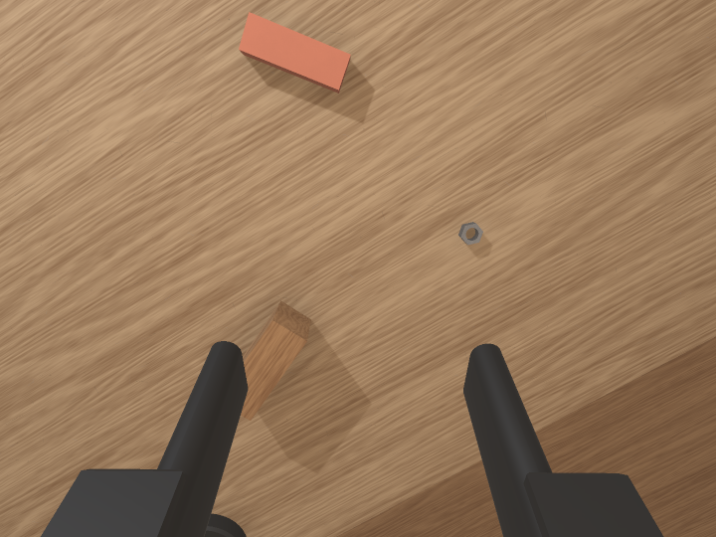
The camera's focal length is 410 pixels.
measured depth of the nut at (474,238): 408 mm
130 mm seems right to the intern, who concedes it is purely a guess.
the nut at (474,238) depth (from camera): 408 mm
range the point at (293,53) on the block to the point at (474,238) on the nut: 234 mm
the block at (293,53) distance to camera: 348 mm
